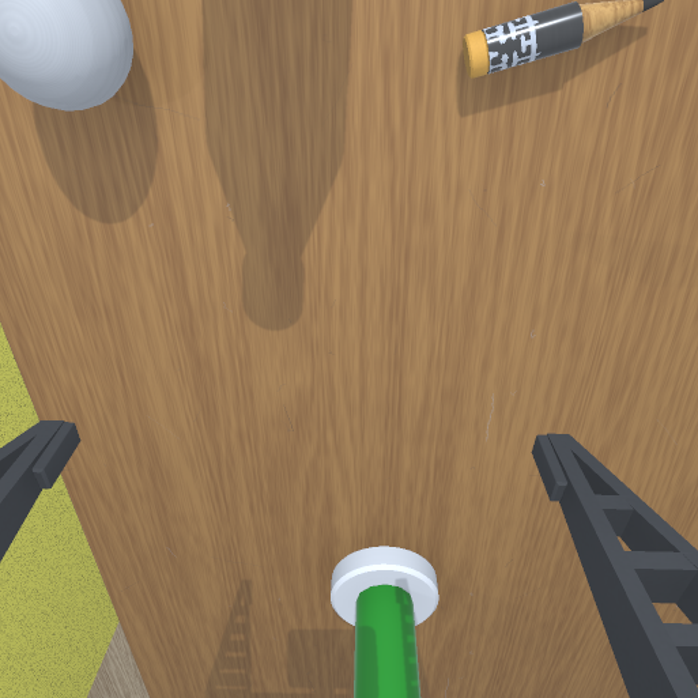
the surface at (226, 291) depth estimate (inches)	12.5
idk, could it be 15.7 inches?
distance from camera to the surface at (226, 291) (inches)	12.5
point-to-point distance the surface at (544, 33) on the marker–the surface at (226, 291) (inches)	8.2
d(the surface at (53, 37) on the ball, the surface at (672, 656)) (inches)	10.2
